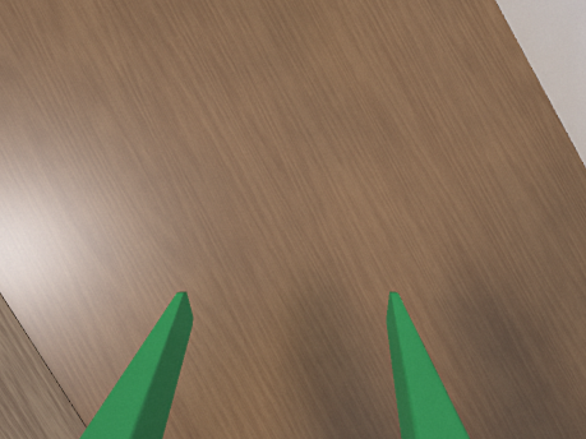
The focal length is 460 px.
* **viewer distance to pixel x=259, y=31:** 8.7 in
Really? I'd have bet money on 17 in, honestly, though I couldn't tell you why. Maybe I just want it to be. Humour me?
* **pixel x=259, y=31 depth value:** 8.7 in
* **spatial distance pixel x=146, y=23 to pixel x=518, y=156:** 7.5 in
